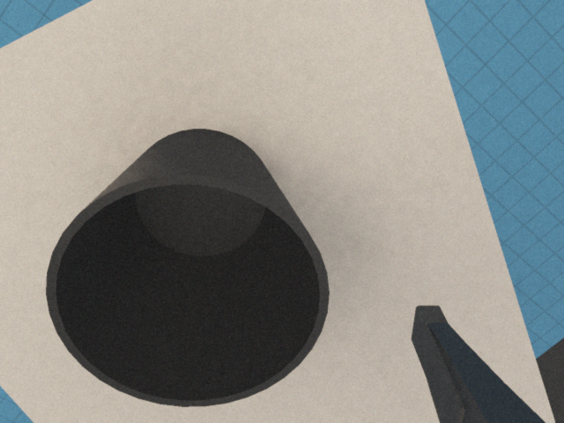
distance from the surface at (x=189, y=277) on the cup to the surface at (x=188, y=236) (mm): 18
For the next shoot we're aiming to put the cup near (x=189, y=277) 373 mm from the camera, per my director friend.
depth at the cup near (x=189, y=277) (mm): 243
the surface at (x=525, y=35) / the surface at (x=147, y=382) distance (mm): 191
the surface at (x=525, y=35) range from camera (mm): 226
